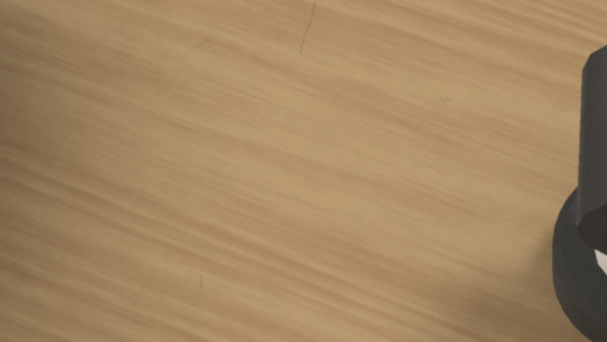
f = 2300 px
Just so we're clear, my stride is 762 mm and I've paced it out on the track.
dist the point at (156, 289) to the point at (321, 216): 84 mm.
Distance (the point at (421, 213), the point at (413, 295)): 42 mm.
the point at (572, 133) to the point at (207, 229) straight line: 177 mm.
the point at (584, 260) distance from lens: 1018 mm.
